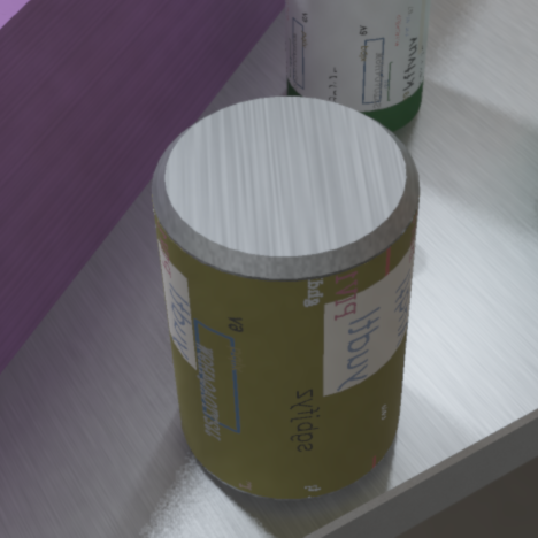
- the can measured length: 0.126 m
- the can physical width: 0.07 m
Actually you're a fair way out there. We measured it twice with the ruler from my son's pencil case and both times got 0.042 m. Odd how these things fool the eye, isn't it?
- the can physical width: 0.042 m
